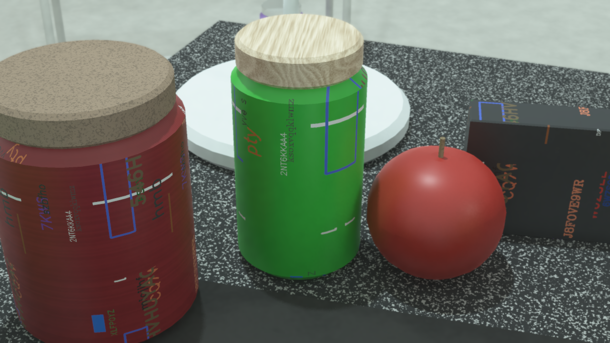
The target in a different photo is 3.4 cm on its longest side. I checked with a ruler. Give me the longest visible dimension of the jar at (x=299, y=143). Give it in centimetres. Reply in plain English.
That's around 12.9 cm.
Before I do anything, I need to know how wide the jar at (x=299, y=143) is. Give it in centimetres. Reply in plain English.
Looks like 6.2 cm.
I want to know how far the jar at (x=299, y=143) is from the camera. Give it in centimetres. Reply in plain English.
Somewhere near 36.9 cm.
